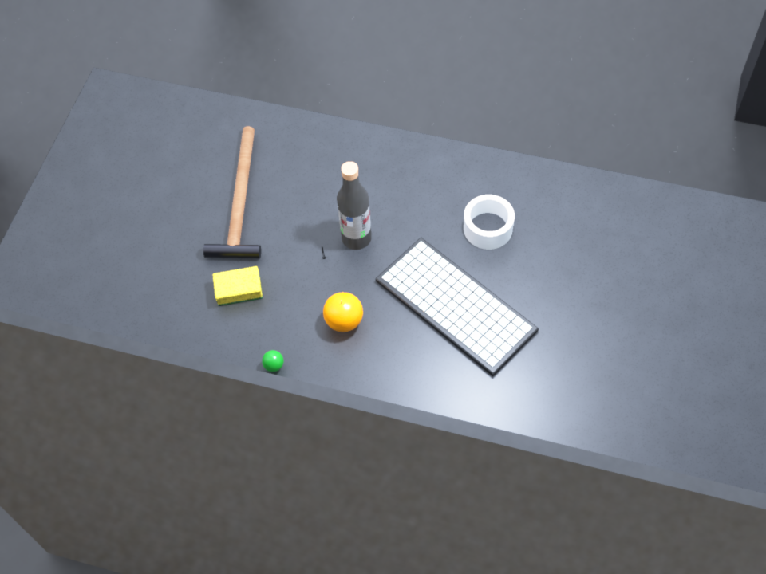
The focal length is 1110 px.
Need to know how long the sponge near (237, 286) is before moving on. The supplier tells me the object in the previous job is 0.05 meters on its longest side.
0.09 meters
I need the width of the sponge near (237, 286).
0.06 meters
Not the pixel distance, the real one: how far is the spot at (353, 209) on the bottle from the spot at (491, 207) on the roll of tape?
0.3 meters
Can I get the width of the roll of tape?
0.09 meters
